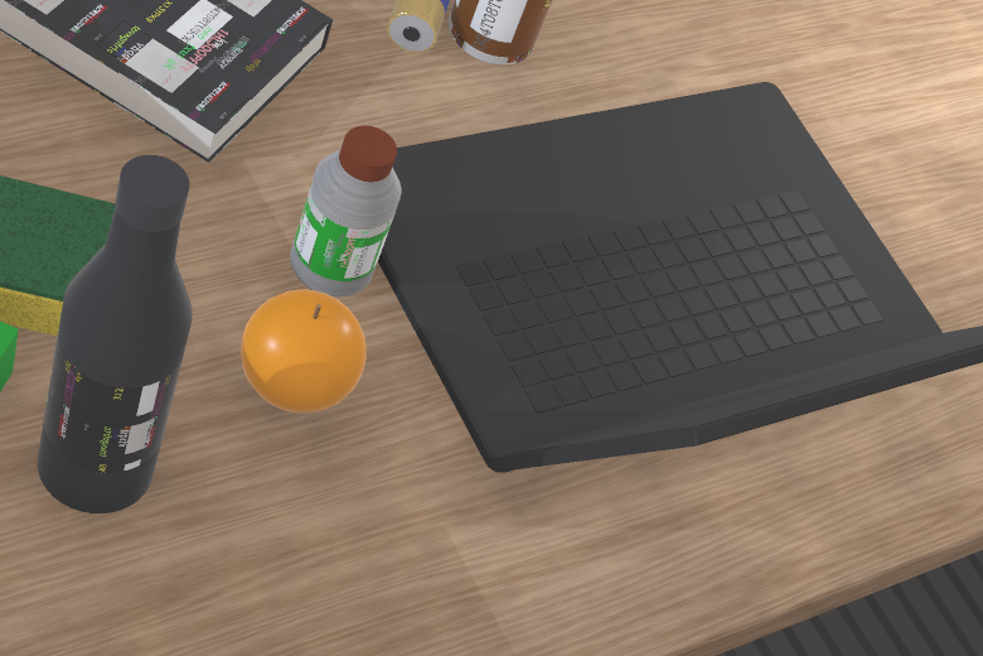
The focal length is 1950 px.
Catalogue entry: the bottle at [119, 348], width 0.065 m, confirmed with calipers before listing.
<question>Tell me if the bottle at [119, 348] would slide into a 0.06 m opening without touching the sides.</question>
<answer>Nope.</answer>
